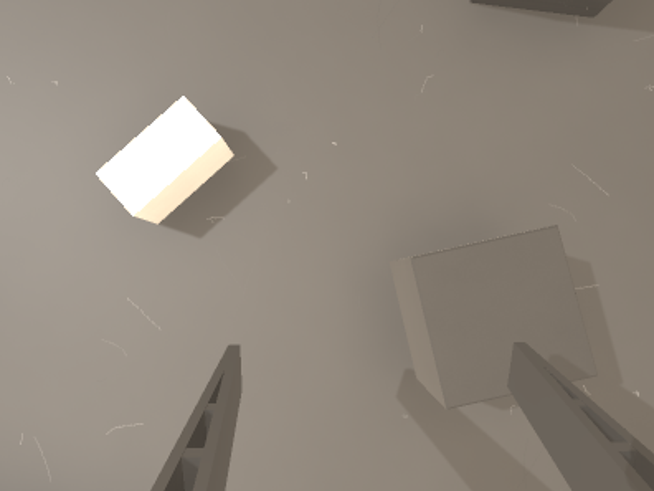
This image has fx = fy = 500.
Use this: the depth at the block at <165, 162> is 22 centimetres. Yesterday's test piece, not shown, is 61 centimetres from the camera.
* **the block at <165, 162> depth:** 22 centimetres.
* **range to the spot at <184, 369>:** 25 centimetres.
